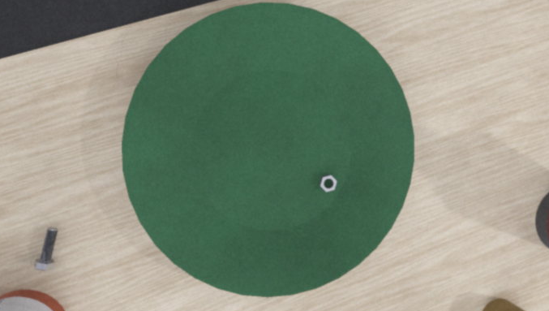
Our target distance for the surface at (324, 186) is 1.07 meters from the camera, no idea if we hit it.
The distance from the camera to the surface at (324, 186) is 0.377 meters.
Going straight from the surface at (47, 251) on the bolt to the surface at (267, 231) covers 0.171 meters.
